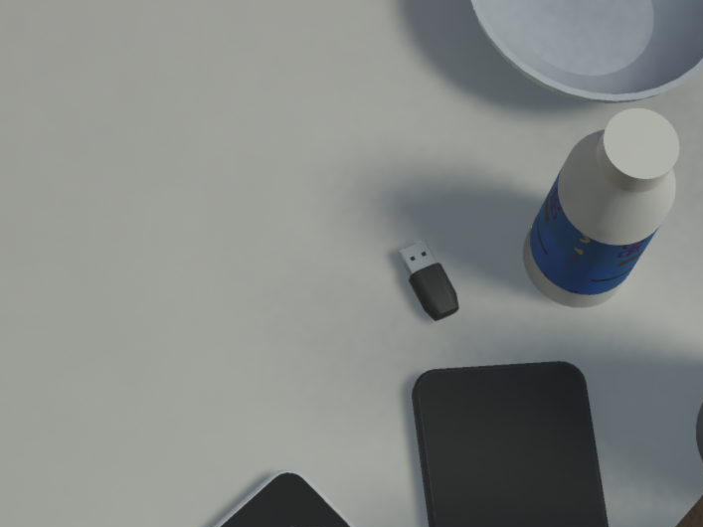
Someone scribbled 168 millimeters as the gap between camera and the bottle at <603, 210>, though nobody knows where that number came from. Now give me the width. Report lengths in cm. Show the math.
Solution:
Depth: about 108.1 cm
Edge pixels: (557, 178), (652, 235)
Apparent span = sqrt((652 - 557)^2 + (235 - 178)^2) = 111 px
Focal length: about 2720 px
Physical span = depth * apparent span / focal length = 108.1 * 111 / 2720 = 4.4 cm
